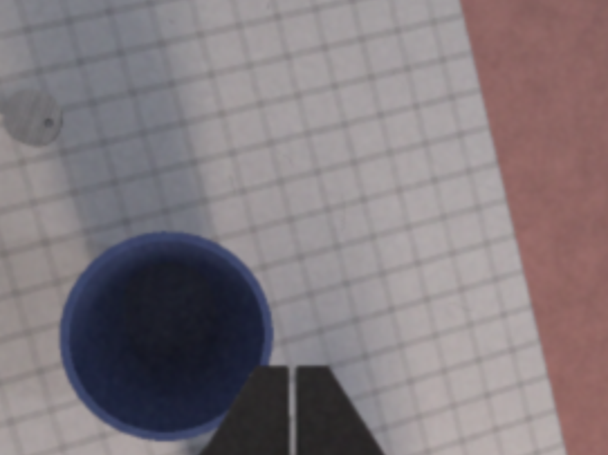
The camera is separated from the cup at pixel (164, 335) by 32.9 cm.
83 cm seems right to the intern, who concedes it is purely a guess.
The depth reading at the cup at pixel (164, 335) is 32.9 cm.
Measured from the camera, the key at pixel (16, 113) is 32 cm away.
